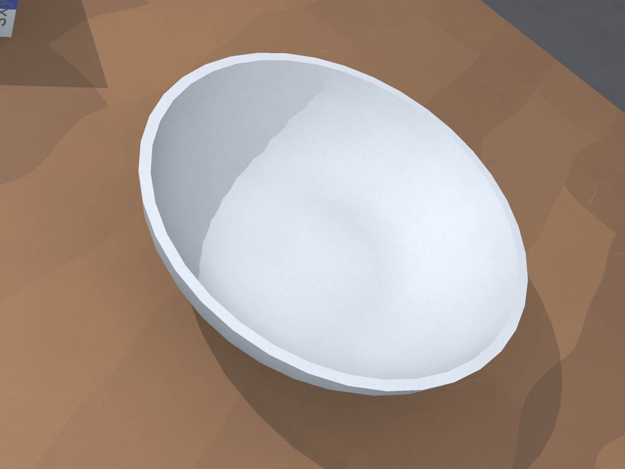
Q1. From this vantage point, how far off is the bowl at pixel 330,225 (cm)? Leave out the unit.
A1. 26.3

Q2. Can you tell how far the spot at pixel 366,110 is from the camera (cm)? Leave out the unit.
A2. 27.4

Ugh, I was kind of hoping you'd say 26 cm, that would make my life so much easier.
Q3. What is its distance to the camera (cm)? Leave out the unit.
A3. 27.4

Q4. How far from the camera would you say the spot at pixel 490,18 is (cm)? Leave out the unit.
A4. 38.2

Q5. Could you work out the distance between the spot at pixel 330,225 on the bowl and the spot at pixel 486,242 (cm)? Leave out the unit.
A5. 4.6

